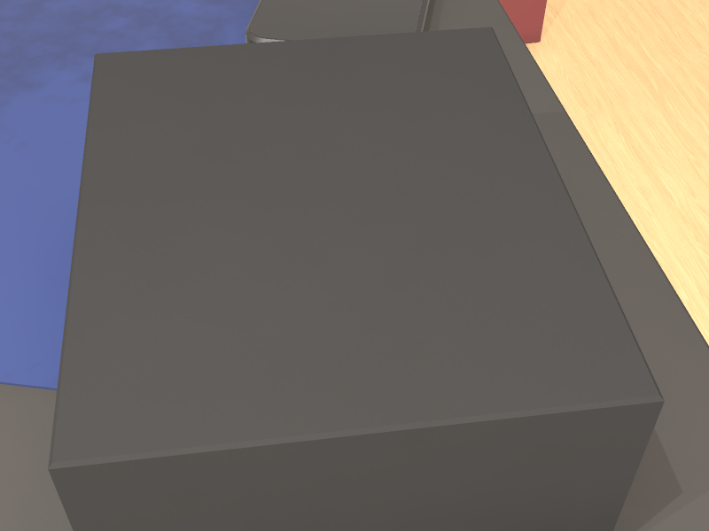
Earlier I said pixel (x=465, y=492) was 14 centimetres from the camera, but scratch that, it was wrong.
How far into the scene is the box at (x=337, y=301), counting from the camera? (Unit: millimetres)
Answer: 190 millimeters.
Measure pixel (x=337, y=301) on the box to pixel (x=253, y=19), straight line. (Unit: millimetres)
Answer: 211 millimeters.
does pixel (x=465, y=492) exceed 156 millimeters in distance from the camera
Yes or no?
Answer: Yes.
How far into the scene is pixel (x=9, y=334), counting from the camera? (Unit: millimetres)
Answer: 263 millimeters.
